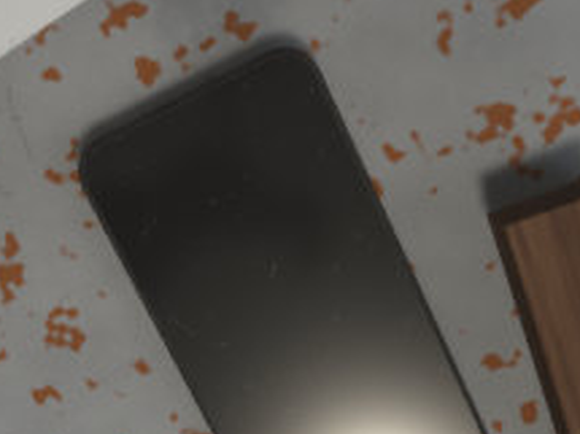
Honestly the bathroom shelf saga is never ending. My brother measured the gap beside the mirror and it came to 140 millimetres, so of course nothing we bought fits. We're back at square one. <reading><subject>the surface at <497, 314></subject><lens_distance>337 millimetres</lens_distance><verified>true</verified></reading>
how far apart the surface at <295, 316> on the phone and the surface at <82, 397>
80 millimetres
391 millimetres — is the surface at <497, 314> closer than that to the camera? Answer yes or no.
yes
